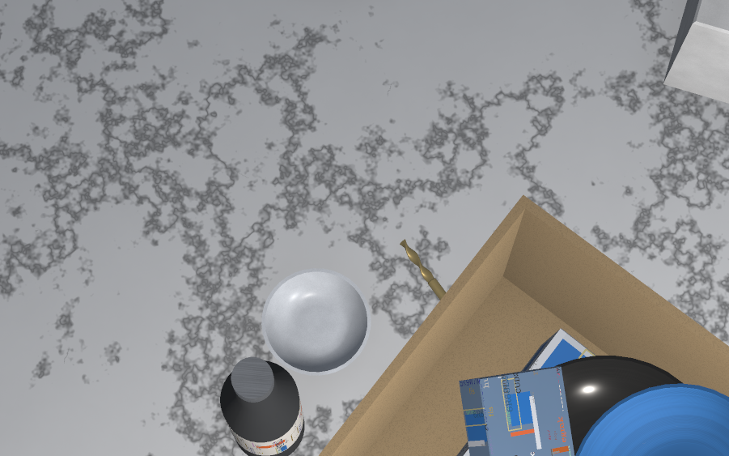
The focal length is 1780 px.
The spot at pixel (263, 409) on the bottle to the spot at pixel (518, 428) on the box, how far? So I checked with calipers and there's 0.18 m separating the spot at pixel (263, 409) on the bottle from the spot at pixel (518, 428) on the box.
0.18 m
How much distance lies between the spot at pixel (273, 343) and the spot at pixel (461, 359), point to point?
0.15 m
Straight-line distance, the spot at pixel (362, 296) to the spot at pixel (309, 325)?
0.05 m
